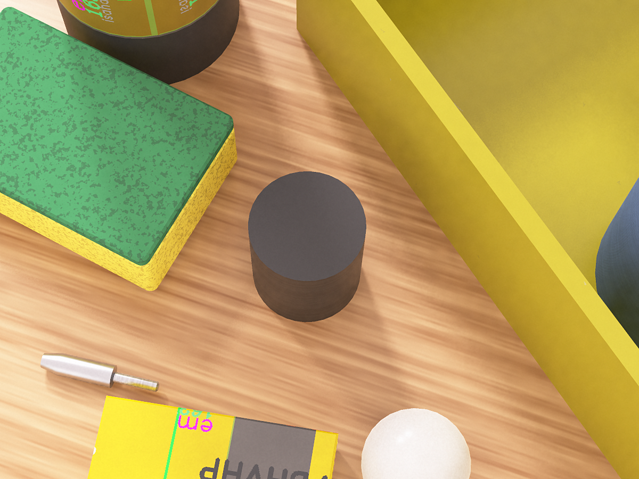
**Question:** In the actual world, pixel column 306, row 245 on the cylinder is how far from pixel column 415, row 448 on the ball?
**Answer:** 8 centimetres

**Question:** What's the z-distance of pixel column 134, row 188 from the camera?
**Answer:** 48 centimetres

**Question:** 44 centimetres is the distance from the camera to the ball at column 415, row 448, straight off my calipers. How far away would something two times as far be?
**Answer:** 88 centimetres

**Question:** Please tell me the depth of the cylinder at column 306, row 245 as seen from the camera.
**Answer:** 46 centimetres

